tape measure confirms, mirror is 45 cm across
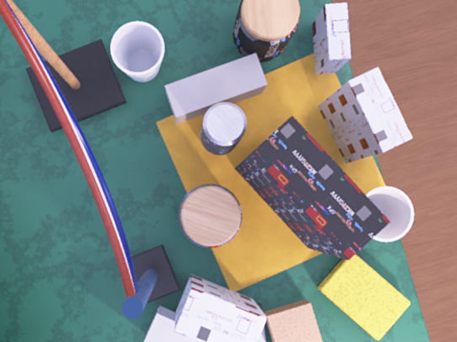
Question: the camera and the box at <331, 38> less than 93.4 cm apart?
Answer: yes

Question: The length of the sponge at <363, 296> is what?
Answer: ~10.9 cm

